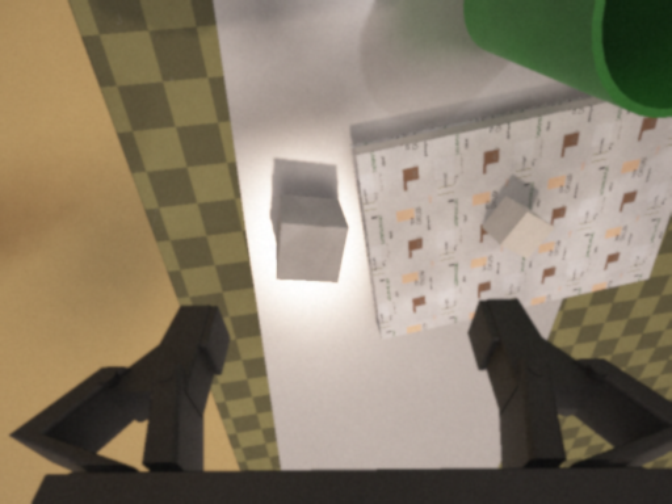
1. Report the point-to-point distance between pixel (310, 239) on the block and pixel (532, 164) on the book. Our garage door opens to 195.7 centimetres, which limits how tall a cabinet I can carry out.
I get 14.6 centimetres.
